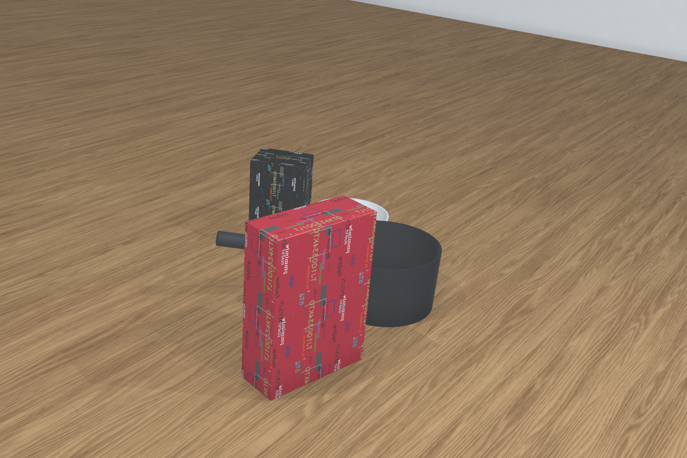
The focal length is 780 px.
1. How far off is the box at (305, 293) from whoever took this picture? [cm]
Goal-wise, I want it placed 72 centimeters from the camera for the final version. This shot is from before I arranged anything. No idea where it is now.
94
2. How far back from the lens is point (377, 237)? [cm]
126
